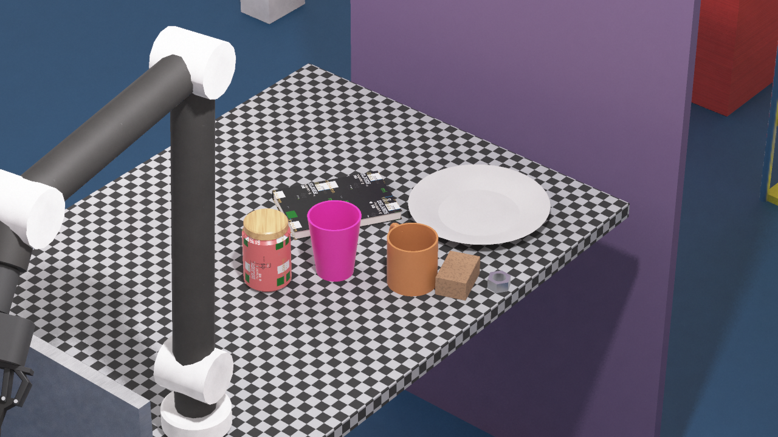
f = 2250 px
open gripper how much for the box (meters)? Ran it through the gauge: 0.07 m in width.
0.07
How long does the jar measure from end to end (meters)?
0.15
